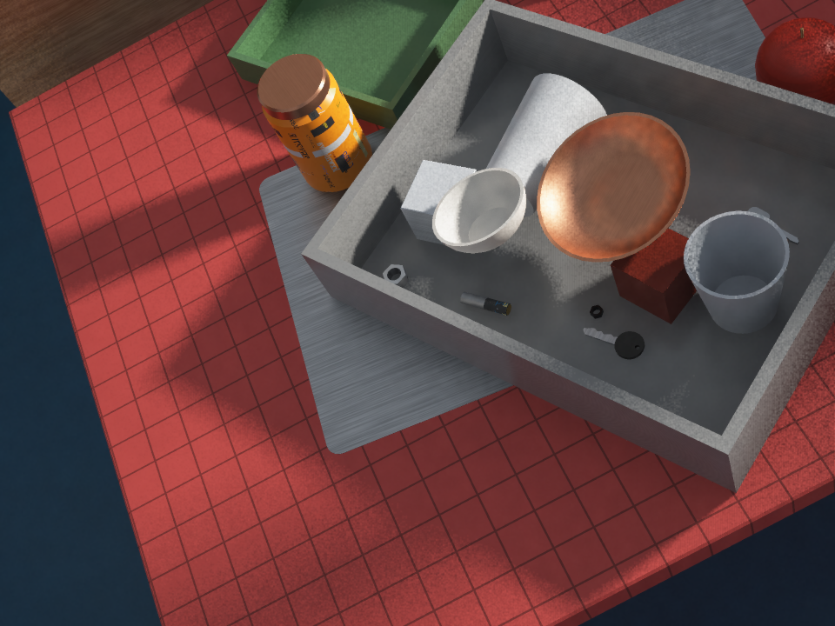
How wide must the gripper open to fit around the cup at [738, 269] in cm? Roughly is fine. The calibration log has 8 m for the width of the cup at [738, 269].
Roughly 8 cm. The 8 m figure must have the wrong number or unit.
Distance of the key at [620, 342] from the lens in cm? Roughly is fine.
102 cm
